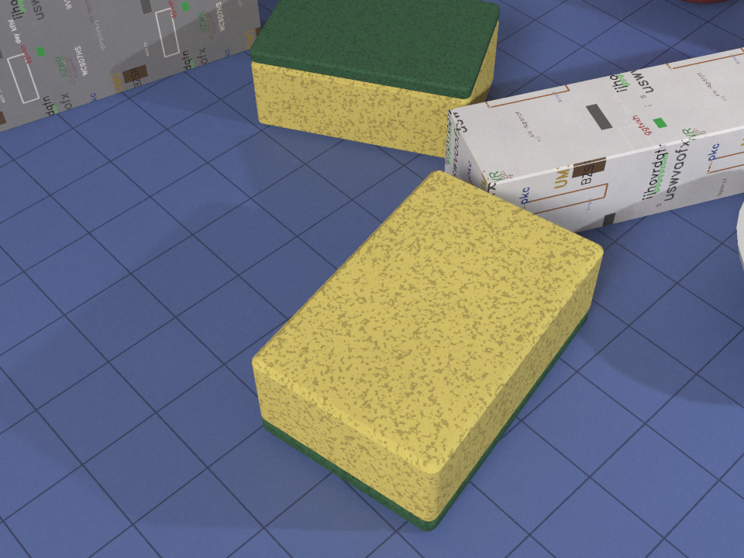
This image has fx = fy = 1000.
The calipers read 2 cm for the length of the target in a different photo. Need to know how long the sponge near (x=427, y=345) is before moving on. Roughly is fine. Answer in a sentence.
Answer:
The span of the sponge near (x=427, y=345) along its longest direction is 11 cm.
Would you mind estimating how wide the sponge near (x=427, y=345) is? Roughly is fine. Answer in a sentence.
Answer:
The true width of the sponge near (x=427, y=345) is 8 cm.
